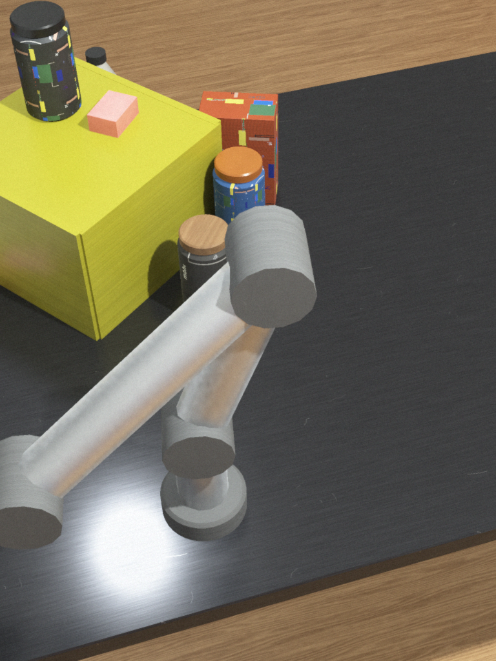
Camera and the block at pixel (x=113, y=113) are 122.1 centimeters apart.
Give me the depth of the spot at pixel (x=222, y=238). 116.7 centimeters.
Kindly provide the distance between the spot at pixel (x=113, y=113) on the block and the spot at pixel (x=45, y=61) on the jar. 9.8 centimeters.
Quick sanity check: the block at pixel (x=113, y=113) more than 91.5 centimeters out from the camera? Yep.
